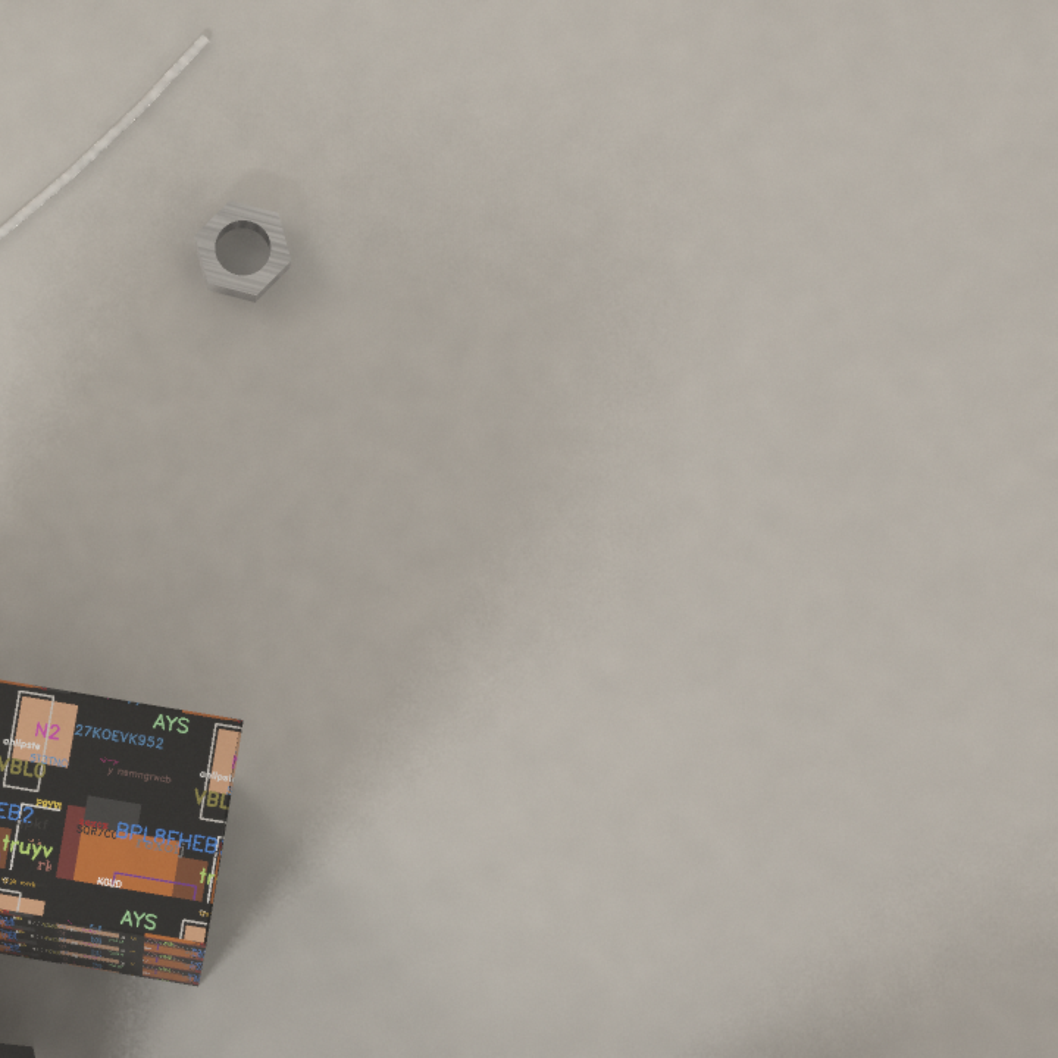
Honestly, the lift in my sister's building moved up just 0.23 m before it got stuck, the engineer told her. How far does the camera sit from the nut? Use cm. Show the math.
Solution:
True size ≈ 3.0 cm
Endpoints: (207, 285), (278, 215)
Size in pixels = sqrt((278 - 207)^2 + (285 - 215)^2) = 100 px
Focal length ≈ 6950 px
Distance = focal length * true size / size in pixels = 6950 * 3.0 / 100 = 208.5 cm
